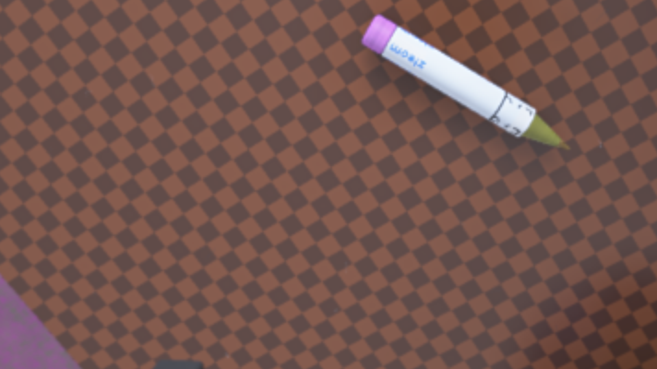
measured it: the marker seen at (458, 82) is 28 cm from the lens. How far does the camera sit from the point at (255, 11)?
29.8 cm
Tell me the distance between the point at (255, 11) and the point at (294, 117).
5.1 cm
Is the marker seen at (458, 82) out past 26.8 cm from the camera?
yes
